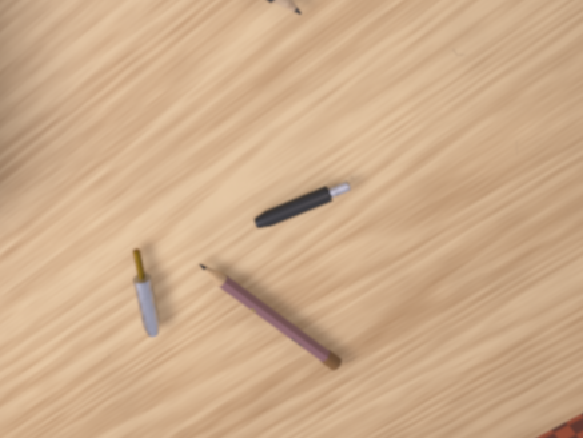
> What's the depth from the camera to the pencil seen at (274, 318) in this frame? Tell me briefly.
16.3 inches, roughly.
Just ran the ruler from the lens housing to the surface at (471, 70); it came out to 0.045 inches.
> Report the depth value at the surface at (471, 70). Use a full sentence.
Roughly 14.1 inches. The 0.045 inches figure must have the wrong number or unit.
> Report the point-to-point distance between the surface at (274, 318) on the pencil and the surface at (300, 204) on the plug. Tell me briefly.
It's about 2.9 inches.
